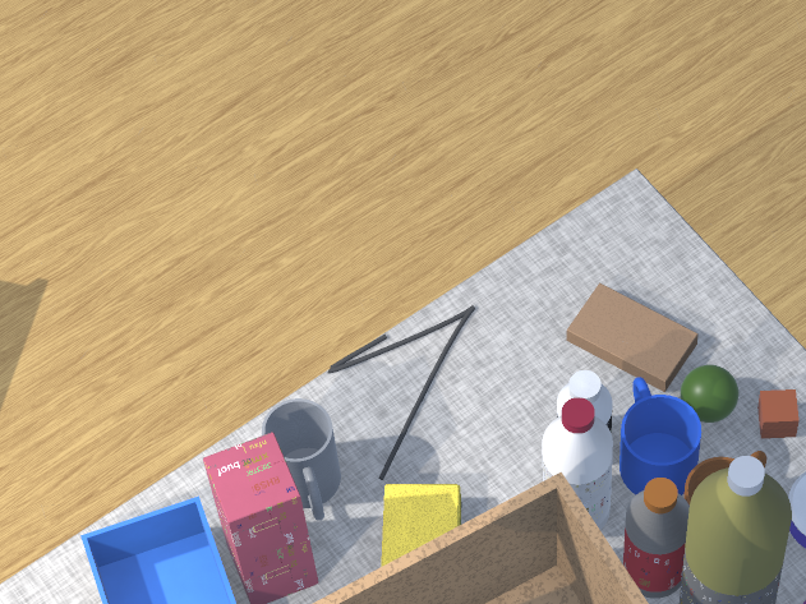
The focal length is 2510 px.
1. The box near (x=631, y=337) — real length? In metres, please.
0.11
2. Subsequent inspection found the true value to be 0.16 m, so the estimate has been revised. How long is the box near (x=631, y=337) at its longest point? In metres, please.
0.16
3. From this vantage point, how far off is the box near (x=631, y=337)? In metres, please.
3.46
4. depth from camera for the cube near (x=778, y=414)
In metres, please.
3.39
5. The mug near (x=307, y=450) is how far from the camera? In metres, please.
3.43
